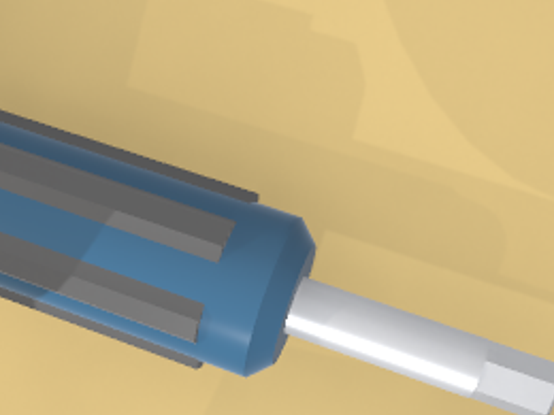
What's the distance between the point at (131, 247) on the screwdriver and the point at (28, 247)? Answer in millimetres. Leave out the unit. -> 14
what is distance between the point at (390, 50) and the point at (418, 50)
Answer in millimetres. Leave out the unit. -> 4
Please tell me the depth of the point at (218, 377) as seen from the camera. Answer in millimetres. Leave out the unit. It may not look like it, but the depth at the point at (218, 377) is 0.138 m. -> 138
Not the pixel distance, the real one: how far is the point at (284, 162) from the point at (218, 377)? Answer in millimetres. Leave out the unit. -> 36
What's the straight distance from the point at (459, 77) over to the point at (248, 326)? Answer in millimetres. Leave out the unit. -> 48
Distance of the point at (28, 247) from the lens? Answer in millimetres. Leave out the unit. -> 115
